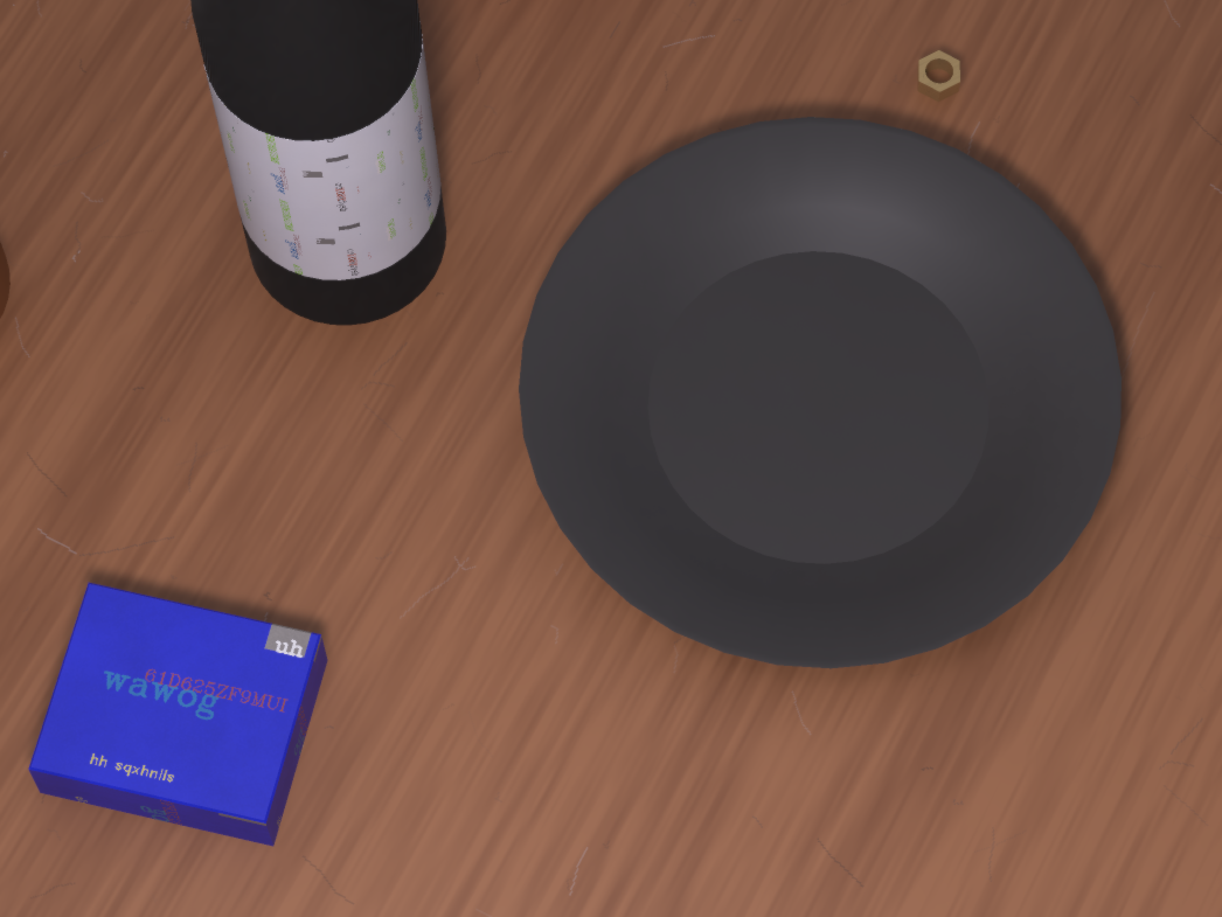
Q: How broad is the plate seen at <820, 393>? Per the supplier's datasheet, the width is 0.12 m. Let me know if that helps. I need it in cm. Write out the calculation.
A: Physical size ≈ 12.0 cm, as given
There's nothing to calculate: the width is 12.0 cm.
